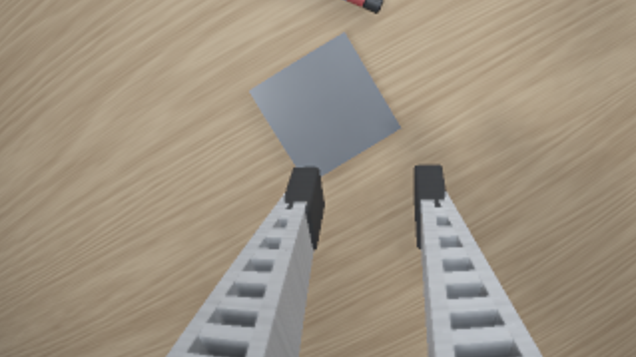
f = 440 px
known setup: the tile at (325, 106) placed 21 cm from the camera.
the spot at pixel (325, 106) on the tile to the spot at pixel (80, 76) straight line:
14 cm
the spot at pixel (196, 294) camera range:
25 cm
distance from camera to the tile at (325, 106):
21 cm
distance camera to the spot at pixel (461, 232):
9 cm
